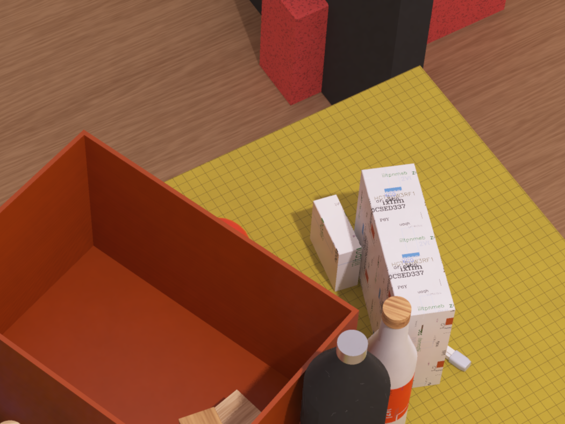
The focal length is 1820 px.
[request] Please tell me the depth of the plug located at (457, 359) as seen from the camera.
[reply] 2.11 metres
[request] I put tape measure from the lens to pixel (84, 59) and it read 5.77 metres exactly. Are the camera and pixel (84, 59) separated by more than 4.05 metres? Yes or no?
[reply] yes
